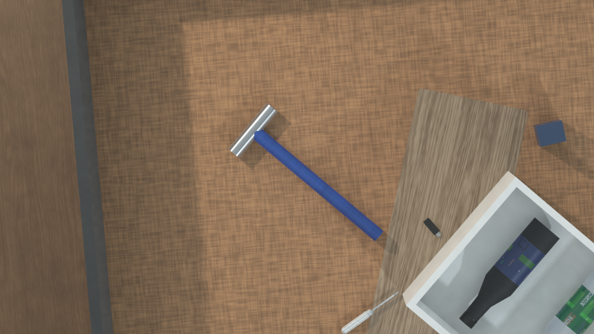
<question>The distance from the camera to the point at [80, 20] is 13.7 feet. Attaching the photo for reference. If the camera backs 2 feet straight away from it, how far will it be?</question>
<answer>15.7 feet</answer>
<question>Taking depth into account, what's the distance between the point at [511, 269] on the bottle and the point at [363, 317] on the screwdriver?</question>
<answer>about 0.9 feet</answer>
